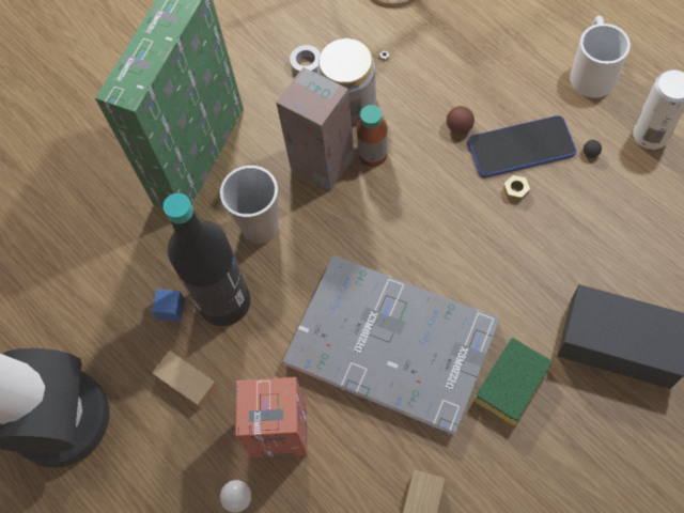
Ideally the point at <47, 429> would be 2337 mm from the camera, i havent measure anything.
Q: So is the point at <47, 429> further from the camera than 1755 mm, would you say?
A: No.
